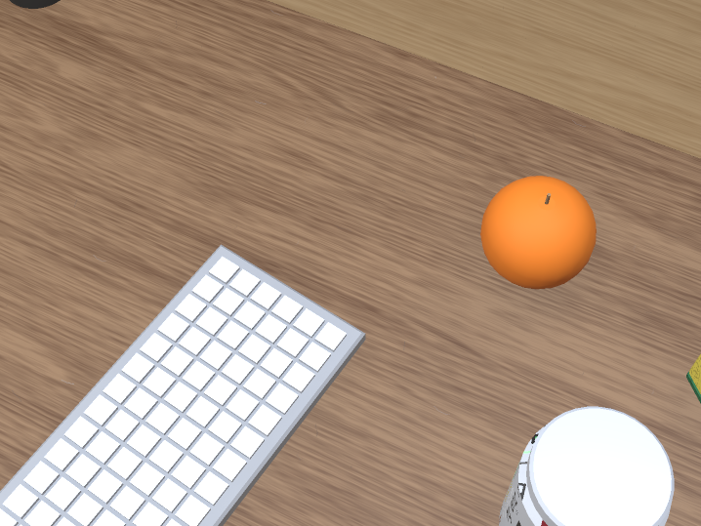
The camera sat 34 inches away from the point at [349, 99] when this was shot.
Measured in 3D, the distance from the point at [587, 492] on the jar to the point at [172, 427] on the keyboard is 11.3 inches.
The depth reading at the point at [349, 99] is 34 inches.
